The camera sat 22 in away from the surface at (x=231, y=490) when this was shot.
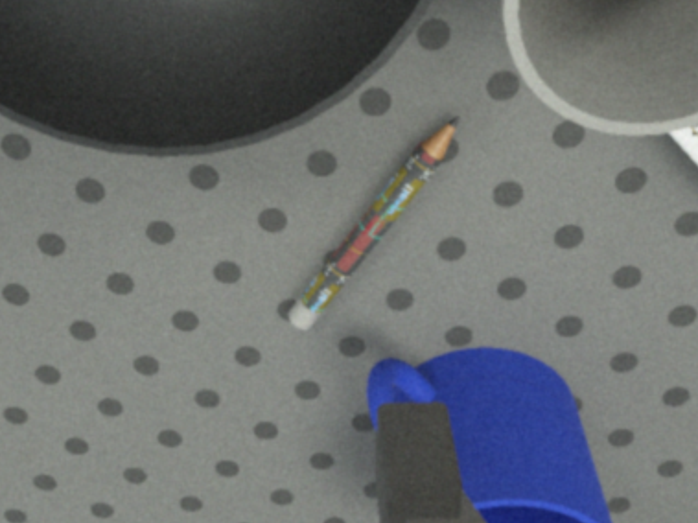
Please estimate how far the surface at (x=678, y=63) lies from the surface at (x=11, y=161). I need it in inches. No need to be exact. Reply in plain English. 12 in
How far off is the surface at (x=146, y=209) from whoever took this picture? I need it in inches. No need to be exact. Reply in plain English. 17 in.
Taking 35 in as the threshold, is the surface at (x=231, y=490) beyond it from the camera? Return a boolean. False
